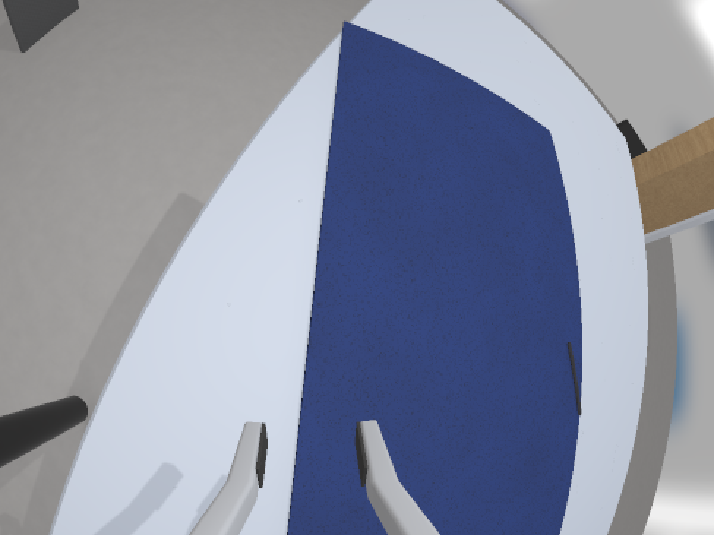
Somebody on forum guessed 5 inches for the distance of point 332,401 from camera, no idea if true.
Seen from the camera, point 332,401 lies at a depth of 7 inches.
